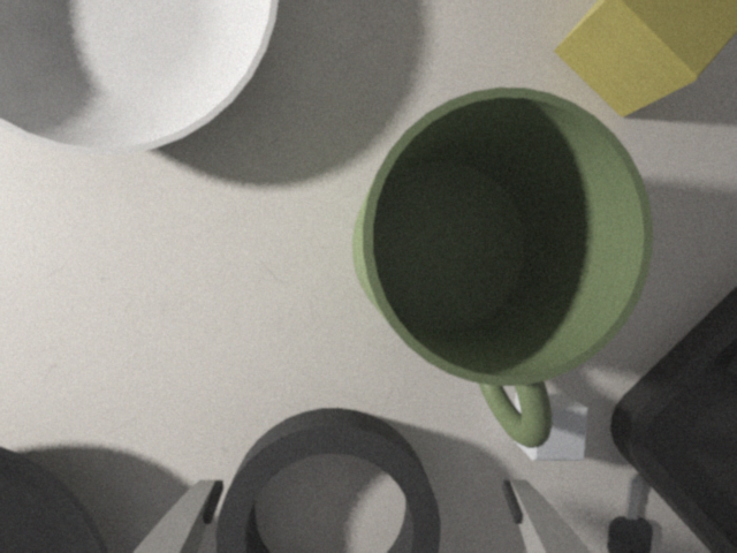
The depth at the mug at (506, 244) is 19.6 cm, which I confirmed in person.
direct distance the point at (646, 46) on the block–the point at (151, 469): 26 cm
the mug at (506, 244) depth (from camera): 19.6 cm
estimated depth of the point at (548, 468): 20.5 cm
